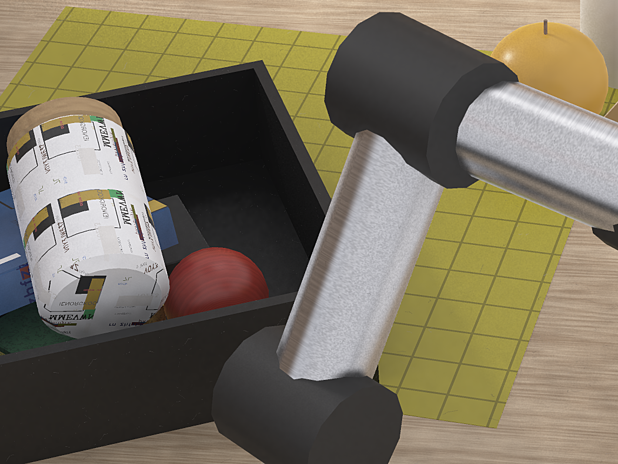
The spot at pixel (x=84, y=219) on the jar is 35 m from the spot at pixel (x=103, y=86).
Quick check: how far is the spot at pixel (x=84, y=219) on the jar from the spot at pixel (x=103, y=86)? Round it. That 35 m doesn't fit this picture. I'd estimate 35 cm.
